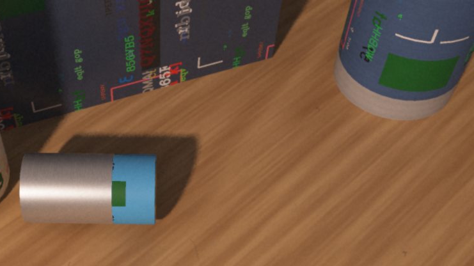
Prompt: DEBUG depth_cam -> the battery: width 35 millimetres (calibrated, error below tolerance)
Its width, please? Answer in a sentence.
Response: The width of the battery is 35 millimetres.

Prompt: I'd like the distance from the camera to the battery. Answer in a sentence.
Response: In camera coordinates, the battery has a depth of 337 millimetres.

